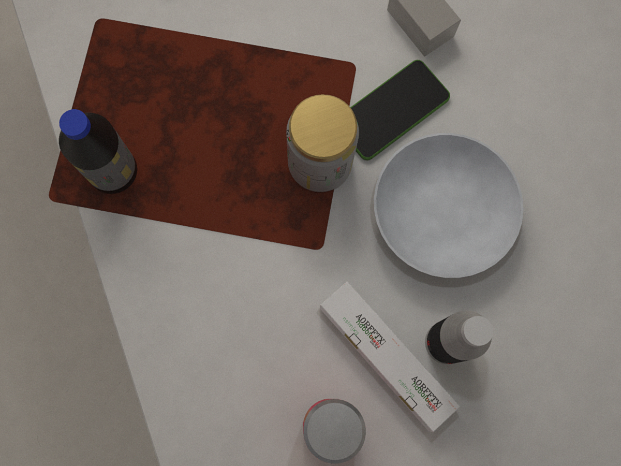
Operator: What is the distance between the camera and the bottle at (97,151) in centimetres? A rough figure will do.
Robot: 83 cm.
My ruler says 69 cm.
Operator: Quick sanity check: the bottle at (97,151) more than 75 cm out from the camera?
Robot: No.
